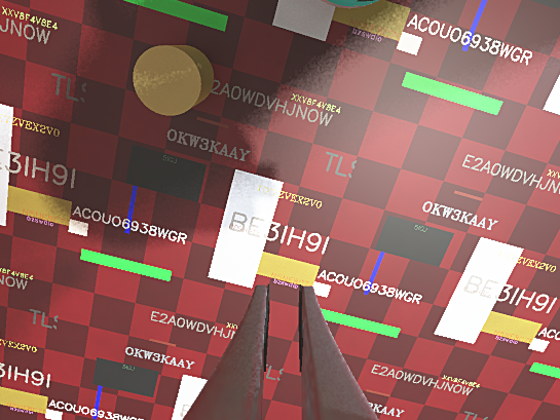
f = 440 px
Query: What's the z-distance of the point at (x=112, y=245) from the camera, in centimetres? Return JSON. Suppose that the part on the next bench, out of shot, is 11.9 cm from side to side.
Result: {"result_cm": 29.9}
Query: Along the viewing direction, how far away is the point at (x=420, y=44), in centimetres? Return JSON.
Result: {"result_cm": 24.7}
